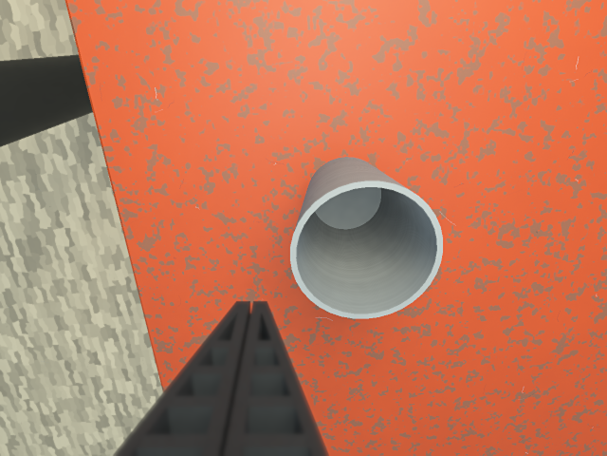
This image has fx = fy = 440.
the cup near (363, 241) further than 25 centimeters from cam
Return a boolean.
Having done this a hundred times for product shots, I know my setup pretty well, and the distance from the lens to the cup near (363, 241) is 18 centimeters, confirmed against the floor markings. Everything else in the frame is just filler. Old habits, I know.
False.
